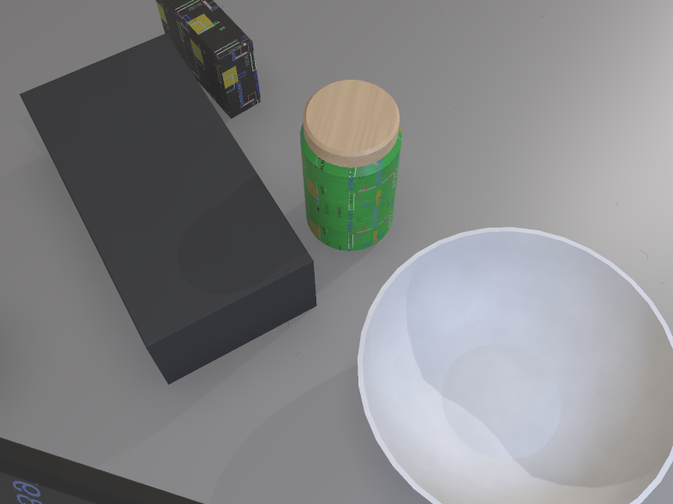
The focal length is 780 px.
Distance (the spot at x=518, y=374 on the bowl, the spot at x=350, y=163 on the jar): 18 cm
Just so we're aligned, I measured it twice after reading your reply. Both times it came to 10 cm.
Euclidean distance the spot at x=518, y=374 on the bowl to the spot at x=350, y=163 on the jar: 10 cm
